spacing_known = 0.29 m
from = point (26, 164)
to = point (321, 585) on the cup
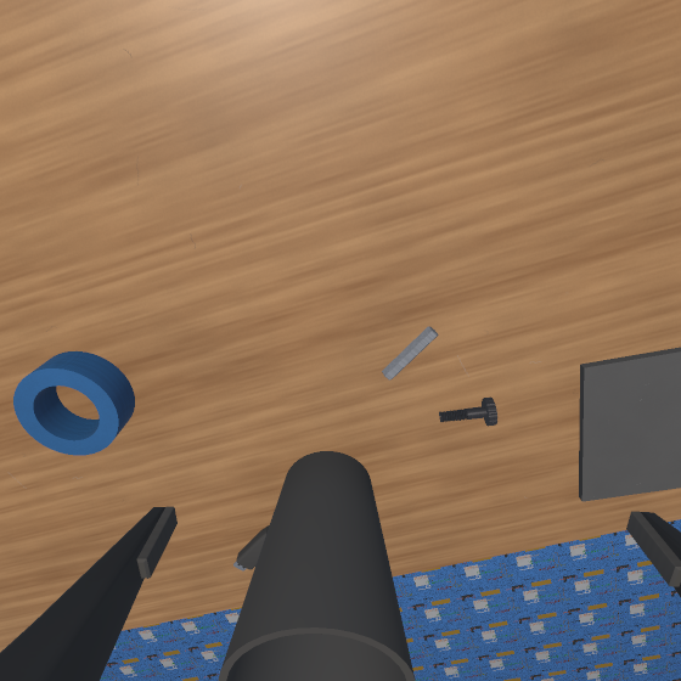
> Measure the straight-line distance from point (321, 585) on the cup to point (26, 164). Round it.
I get 0.29 m.
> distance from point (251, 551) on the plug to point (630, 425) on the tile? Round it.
0.31 m
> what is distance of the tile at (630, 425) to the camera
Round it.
The depth is 0.32 m.
